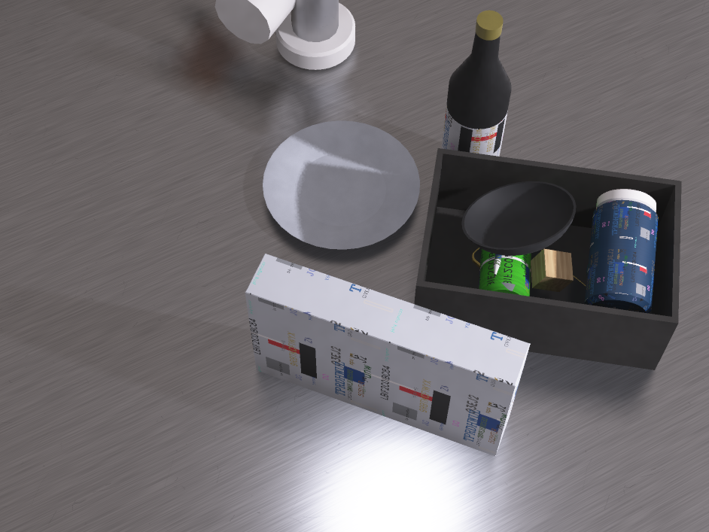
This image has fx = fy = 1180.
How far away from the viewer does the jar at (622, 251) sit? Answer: around 1.37 metres
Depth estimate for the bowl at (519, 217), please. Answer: around 1.45 metres
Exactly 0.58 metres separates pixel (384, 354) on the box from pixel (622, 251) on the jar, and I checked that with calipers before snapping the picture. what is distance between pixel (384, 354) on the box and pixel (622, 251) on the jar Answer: 0.58 metres
